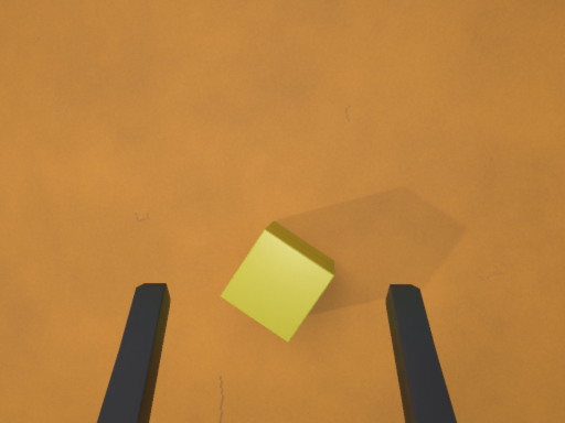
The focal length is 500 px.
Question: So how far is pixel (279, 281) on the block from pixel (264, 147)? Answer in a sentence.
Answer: Taking depth into account, pixel (279, 281) on the block and pixel (264, 147) are 5.2 cm apart.

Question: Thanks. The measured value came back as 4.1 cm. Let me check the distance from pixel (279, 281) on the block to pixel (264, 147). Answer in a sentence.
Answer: A straight line from pixel (279, 281) on the block to pixel (264, 147) would be 4.1 cm long.

